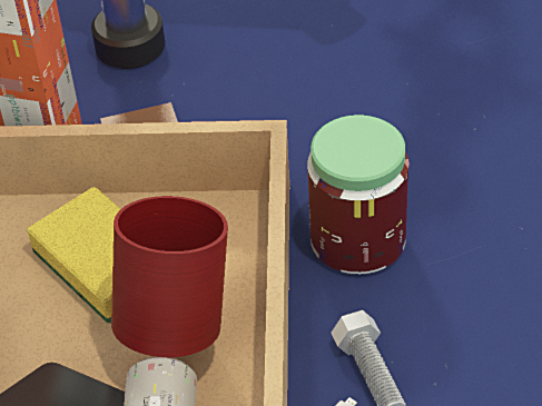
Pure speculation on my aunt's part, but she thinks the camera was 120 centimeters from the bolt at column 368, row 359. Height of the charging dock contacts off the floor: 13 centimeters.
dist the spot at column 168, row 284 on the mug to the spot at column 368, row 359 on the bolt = 17.1 centimeters
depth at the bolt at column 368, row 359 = 100.3 centimeters
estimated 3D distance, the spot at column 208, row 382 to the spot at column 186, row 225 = 12.4 centimeters
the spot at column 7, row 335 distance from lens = 106.2 centimeters
